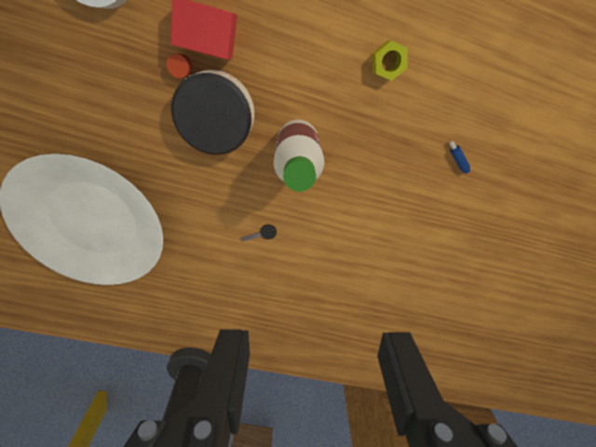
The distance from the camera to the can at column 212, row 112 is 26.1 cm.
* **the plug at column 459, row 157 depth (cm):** 30.5
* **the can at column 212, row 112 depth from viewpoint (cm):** 26.1
